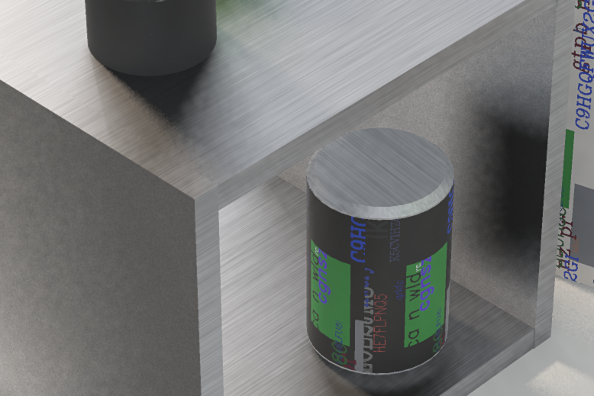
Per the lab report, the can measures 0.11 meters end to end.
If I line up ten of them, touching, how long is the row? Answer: 1.1 meters
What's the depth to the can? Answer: 1.15 meters
